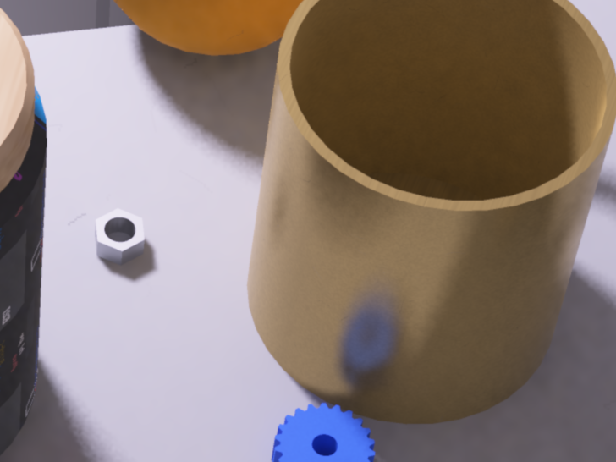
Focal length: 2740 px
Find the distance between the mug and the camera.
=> 75.2 cm
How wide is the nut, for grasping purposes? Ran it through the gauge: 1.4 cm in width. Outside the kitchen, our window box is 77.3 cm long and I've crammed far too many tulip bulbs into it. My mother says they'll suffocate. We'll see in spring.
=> 1.4 cm
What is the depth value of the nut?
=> 81.4 cm
